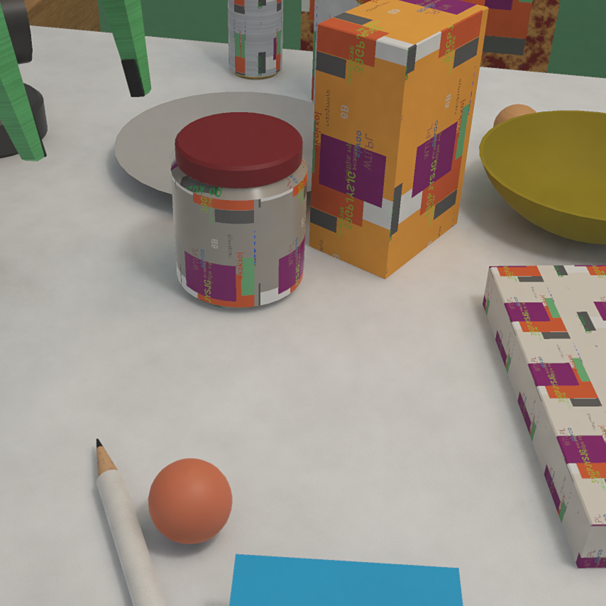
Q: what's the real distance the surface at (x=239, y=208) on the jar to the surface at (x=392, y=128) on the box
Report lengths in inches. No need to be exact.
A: 4
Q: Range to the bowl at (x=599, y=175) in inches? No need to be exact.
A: 29
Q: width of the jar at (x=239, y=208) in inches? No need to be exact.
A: 3
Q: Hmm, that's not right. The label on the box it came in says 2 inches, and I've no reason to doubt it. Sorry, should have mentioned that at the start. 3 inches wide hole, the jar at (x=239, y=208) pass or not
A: yes
